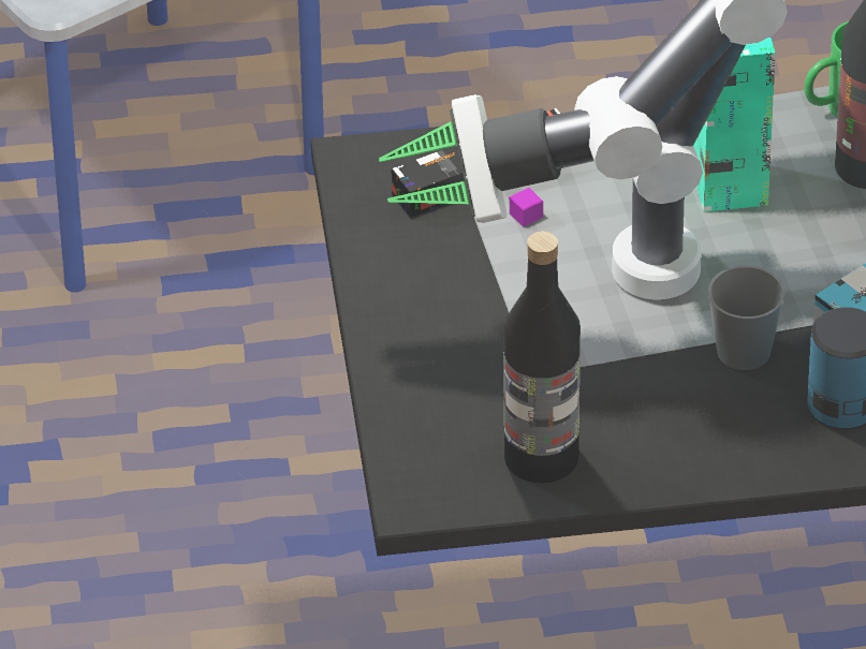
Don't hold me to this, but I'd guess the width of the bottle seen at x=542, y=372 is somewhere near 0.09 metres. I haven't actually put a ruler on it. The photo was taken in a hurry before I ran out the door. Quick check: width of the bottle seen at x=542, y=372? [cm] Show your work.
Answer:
Depth ≈ 498.3 cm
Edge pixels: (504, 357), (580, 357)
Span in the image = 580 - 504 = 76 px
Focal length ≈ 5010 px
True span = depth × span in the image / focal length = 498.3 × 76 / 5010 = 7.6 cm
